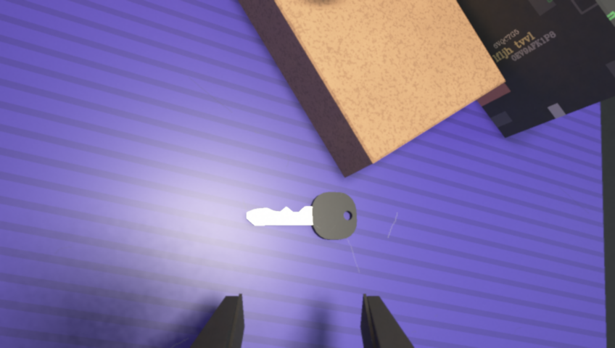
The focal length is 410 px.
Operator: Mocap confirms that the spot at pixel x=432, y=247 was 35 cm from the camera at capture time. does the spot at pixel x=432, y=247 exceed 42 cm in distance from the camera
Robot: No
